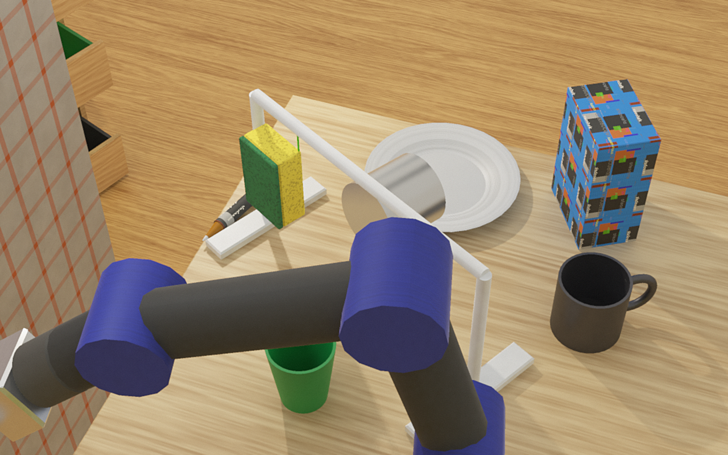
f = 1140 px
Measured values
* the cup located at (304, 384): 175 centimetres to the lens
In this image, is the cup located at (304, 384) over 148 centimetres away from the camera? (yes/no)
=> yes
